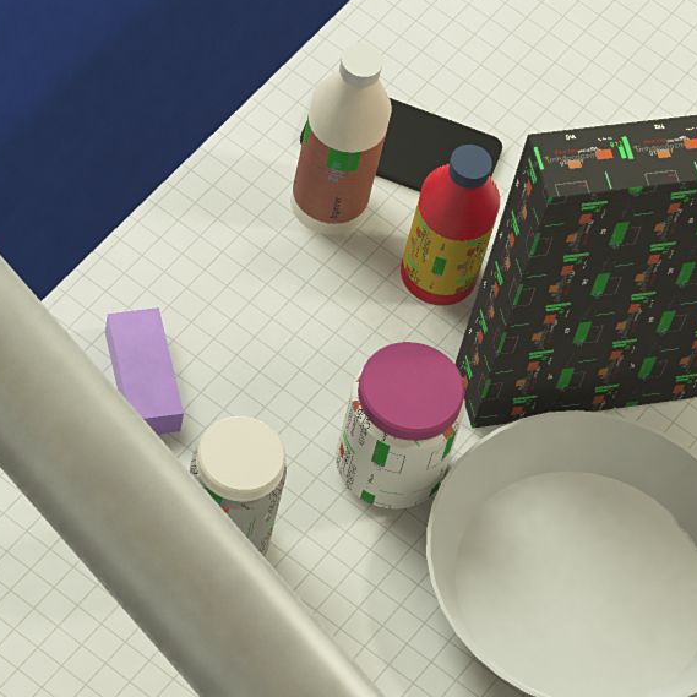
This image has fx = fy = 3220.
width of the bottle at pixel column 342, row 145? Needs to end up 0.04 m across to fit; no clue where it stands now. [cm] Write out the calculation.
Distance from the camera: about 236.1 cm
Edge pixels: (305, 129), (381, 148)
Apparent span = sqrt((381 - 305)^2 + (148 - 129)^2) = 78 px
True span = distance from the camera * apparent span / focal length = 236.1 * 78 / 3220 = 5.7 cm
